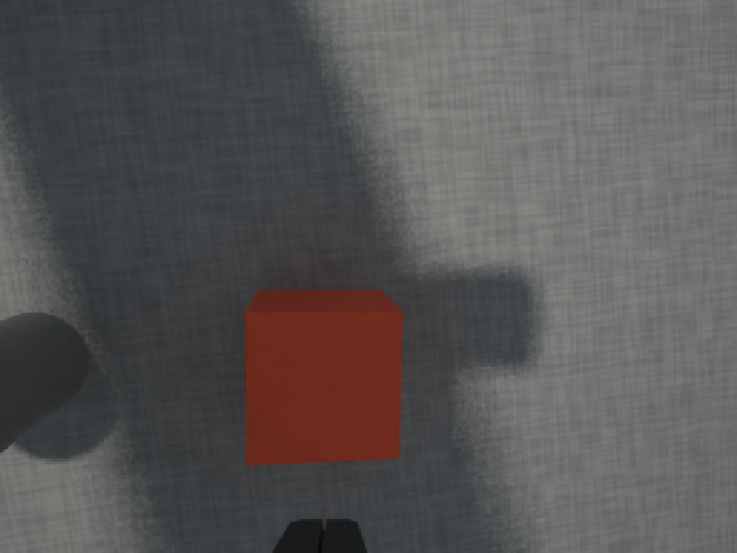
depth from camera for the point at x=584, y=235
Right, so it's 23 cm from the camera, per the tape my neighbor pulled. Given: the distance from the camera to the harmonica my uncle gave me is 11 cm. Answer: 23 cm
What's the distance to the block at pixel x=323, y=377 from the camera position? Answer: 17.2 cm
